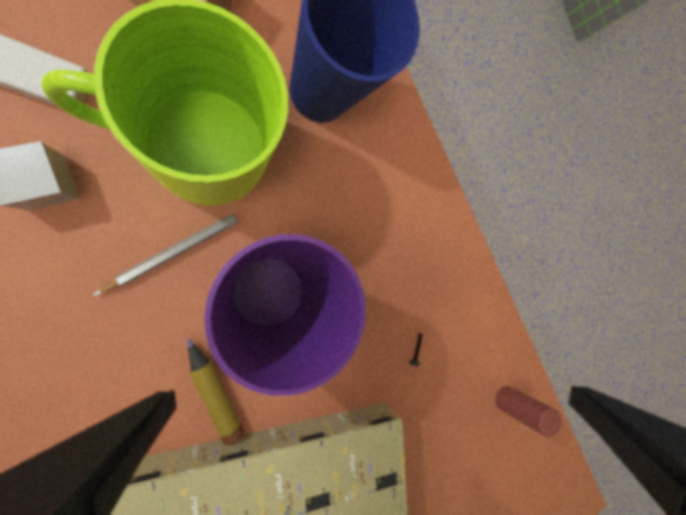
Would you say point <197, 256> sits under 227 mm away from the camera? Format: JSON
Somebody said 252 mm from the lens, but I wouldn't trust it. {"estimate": false}
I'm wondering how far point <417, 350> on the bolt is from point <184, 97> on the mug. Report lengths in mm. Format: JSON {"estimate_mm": 295}
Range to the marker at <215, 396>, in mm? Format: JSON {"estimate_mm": 271}
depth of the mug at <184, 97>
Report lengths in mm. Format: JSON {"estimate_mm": 272}
